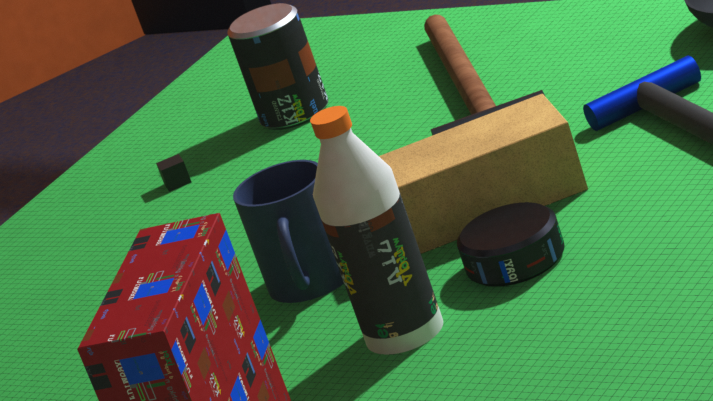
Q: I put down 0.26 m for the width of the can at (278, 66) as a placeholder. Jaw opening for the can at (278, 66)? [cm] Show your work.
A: Depth ≈ 230.4 cm
Endpoints: (244, 79), (312, 54)
Size in the image = sqrt((312 - 244)^2 + (79 - 54)^2) = 72 px
Focal length ≈ 2290 px
Real size = depth * size in the image / focal length = 230.4 * 72 / 2290 = 7.2 cm
